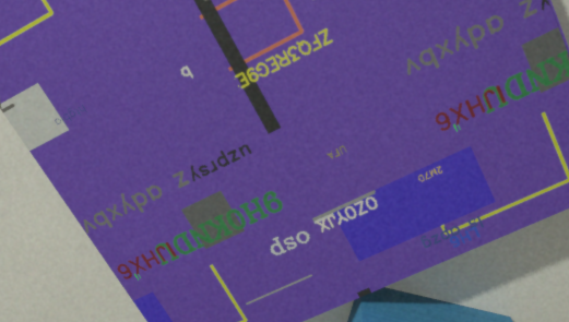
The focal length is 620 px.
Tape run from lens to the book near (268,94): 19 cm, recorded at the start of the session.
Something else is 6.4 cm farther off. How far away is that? 25.4 cm
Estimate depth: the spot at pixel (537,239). Around 21.5 cm
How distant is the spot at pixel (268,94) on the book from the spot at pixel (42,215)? Around 9.9 cm
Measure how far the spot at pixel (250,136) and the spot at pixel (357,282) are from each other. Around 6.1 cm
